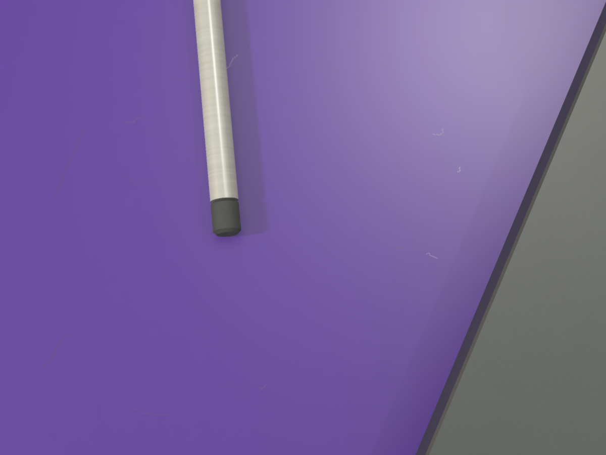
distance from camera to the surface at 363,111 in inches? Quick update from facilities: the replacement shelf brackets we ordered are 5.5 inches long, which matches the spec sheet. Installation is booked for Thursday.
I'd say 14 inches.

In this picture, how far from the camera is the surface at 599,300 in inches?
Around 12.2 inches.

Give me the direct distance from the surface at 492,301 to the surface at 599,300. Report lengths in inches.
approx 1.1 inches

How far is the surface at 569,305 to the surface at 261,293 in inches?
3.5 inches or so.

